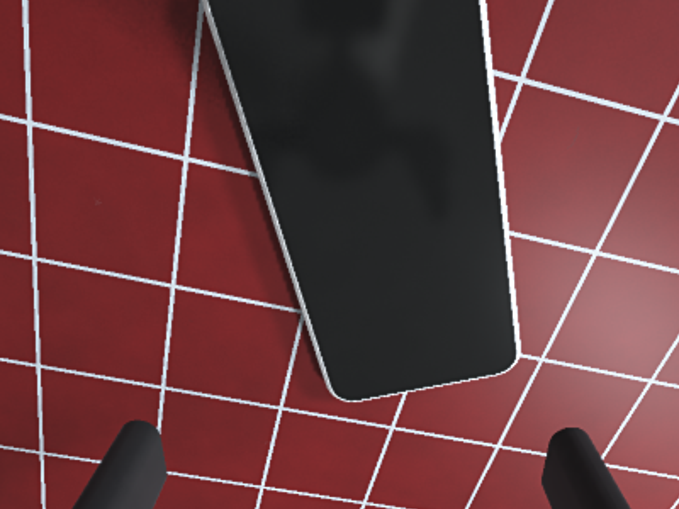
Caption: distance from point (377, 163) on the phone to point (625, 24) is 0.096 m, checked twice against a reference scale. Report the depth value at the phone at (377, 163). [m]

The depth is 0.188 m.

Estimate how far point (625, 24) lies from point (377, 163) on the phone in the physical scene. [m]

According to the information above, 0.096 m.

